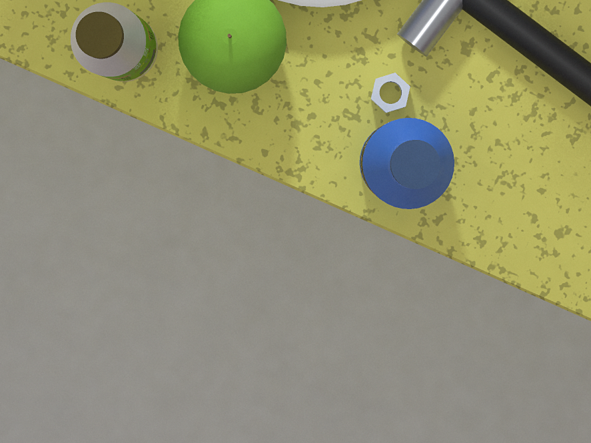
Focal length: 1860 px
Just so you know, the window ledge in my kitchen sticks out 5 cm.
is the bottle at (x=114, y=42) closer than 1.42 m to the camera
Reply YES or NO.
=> YES
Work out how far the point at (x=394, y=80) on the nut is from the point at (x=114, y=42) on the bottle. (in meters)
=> around 0.23 m
